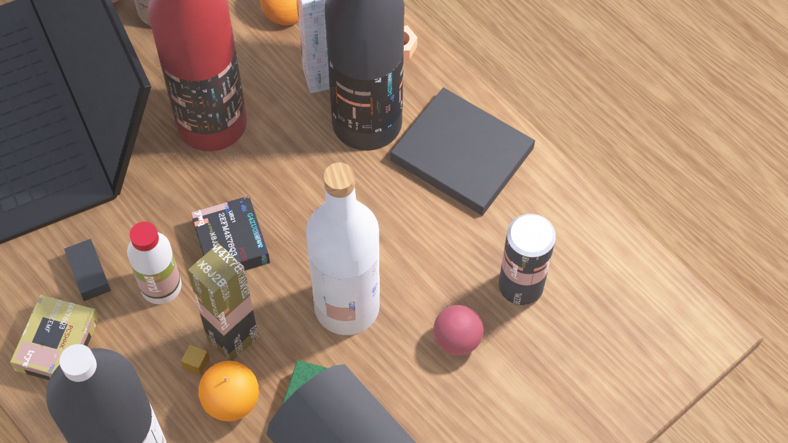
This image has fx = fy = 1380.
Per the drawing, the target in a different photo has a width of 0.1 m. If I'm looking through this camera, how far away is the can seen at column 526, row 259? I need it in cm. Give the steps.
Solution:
True size ≈ 5.2 cm
Endpoints: (503, 254), (549, 264)
Size in pixels = √((549 − 503)² + (264 − 254)²) = 47 px
Distance from the camera = focal length × true size ÷ size in pixels = 1380 × 5.2 ÷ 47 = 152.7 cm
